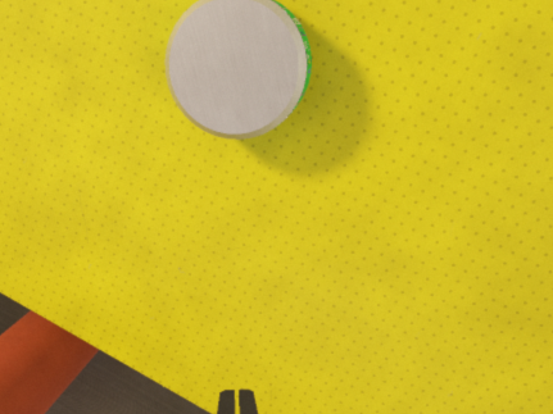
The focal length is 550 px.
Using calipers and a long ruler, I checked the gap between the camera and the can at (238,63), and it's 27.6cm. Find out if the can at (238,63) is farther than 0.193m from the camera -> Yep.
